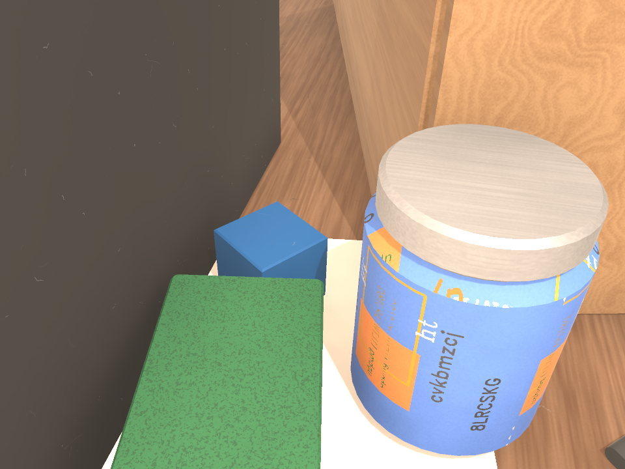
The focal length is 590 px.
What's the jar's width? 7 cm
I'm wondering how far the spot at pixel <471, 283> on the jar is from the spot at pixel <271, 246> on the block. 11 cm
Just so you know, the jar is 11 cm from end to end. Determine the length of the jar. 11 cm
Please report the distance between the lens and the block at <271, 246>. 24 cm
